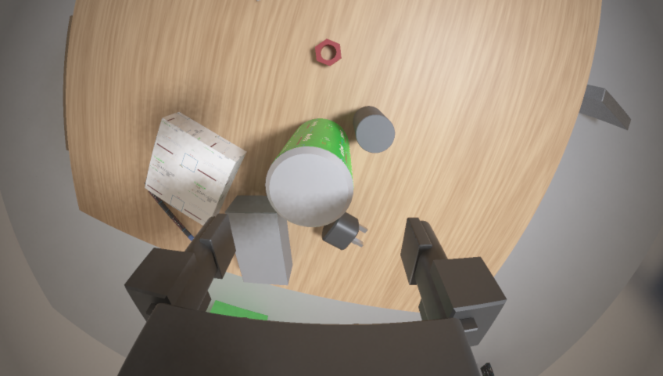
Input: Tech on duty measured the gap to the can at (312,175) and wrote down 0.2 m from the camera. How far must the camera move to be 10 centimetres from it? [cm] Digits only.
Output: 10
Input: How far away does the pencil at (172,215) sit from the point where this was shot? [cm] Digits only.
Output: 37.4
